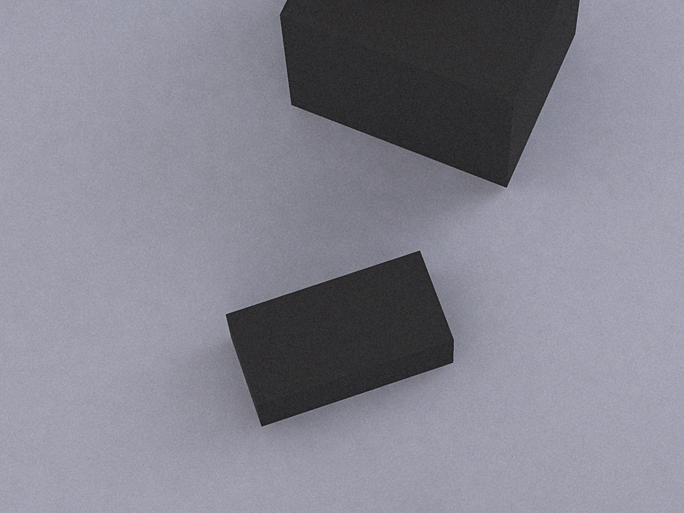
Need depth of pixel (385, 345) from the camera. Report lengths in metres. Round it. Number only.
0.86

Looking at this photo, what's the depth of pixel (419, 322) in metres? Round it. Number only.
0.87

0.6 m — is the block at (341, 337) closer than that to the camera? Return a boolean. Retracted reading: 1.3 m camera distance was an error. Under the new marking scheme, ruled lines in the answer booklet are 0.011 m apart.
False

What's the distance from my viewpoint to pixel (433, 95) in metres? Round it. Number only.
0.86

